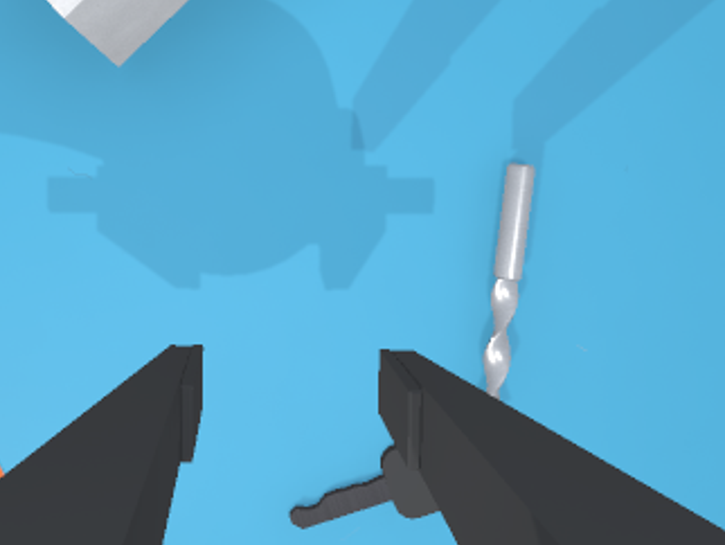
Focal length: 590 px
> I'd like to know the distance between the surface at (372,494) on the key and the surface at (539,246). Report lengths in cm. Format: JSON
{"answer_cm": 9.7}
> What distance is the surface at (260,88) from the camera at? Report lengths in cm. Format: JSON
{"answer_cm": 18.1}
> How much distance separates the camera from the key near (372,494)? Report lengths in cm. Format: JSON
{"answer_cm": 21}
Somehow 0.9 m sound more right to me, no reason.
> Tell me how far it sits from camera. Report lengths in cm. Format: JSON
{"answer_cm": 21}
